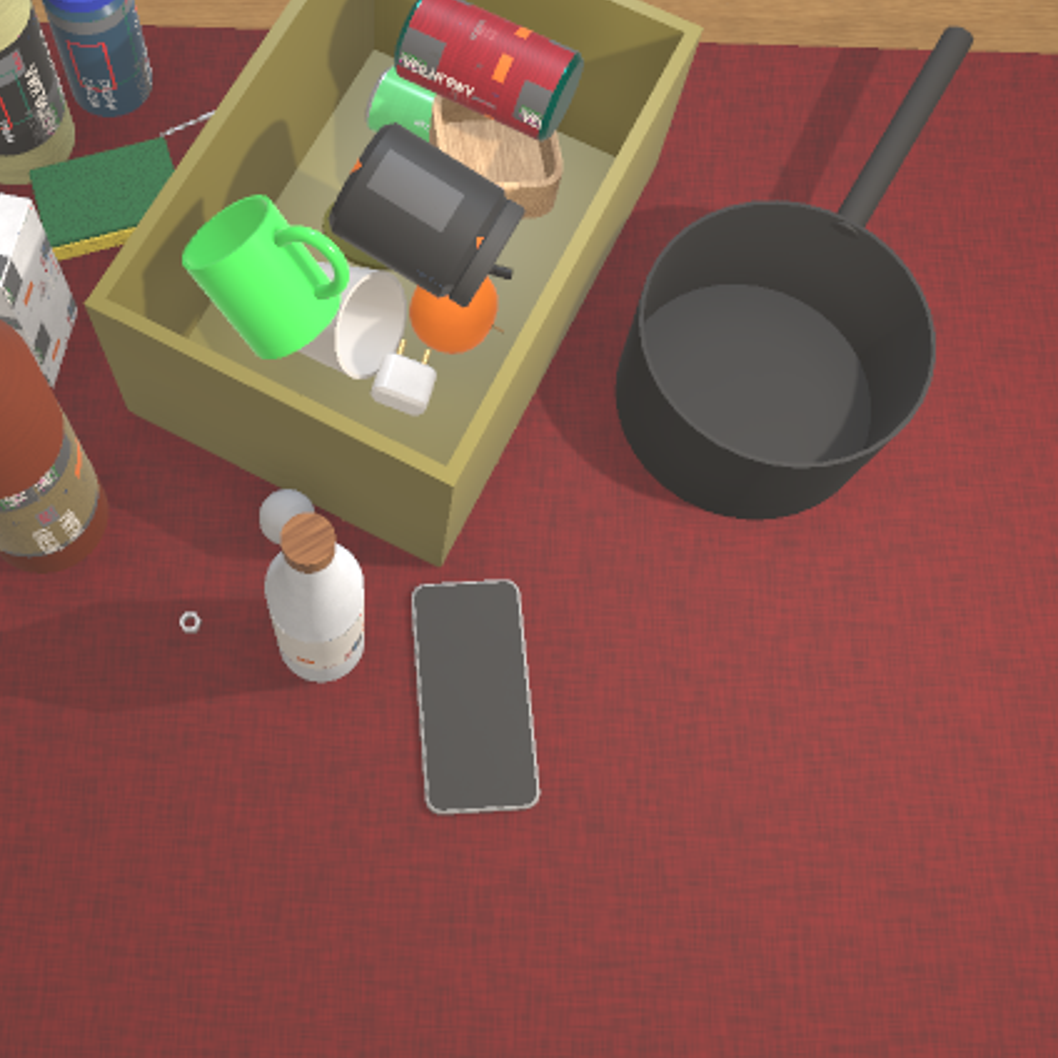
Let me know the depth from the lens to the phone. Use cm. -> 94.9 centimeters
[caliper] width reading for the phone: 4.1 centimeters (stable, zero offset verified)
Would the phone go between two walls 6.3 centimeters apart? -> yes
